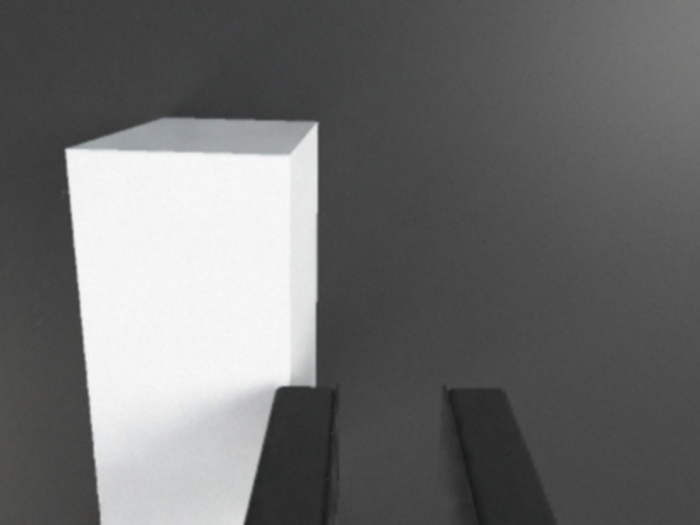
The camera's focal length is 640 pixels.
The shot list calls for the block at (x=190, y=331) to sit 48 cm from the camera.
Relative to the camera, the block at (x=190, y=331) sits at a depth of 12.6 cm.
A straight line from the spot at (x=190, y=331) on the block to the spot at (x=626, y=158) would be 11.9 cm long.
